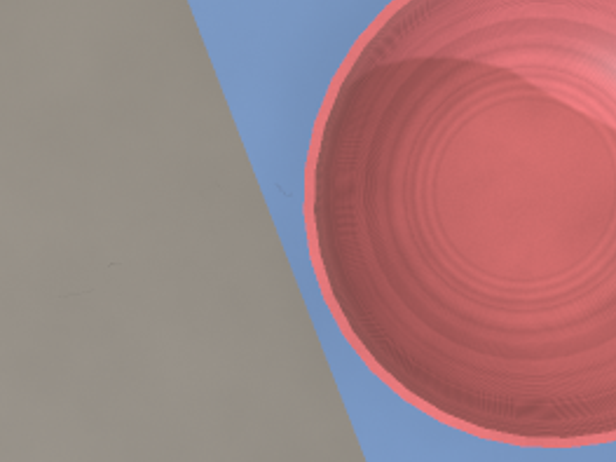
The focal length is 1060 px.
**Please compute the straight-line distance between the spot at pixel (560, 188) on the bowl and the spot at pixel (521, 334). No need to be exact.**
2 inches

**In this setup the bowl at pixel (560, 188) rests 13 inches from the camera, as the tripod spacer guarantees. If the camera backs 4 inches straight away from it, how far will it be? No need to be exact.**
17 inches

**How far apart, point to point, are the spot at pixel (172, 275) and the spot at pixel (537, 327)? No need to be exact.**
5 inches

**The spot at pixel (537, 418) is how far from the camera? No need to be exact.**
12 inches

